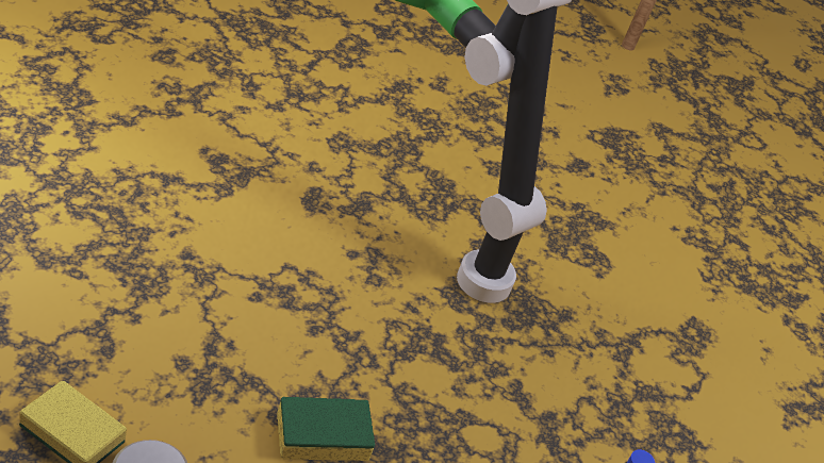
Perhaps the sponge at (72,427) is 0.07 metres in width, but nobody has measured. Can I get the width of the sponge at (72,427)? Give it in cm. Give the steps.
Distance from the camera ≈ 131.7 cm
Edge pixels: (53, 451), (91, 402)
Size in the image = √((91 − 53)² + (451 − 402)²) = 62 px
Focal length ≈ 1150 px
True size = distance from the camera × size in the image ÷ focal length = 131.7 × 62 ÷ 1150 = 7.1 cm
